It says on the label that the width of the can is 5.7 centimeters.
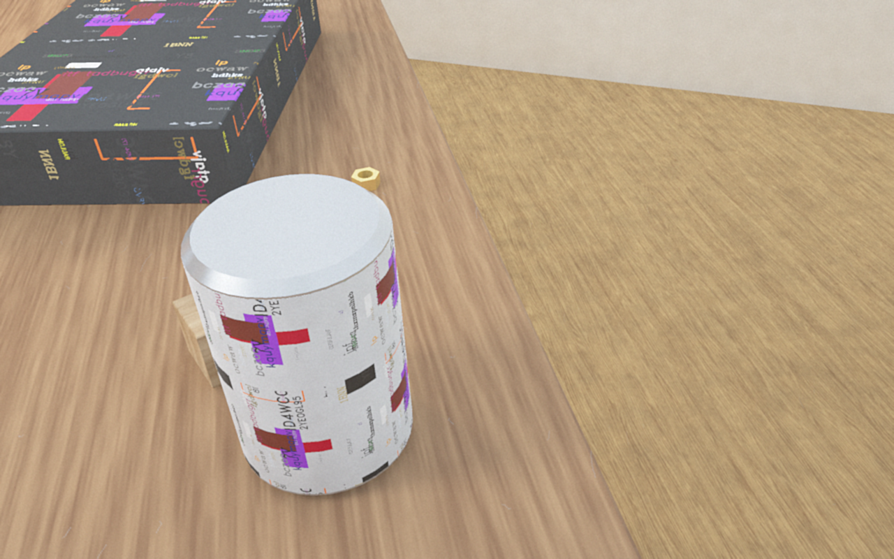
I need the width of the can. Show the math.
Actual size: about 5.7 cm (your figure)
There's nothing to calculate: the width is 5.7 cm.
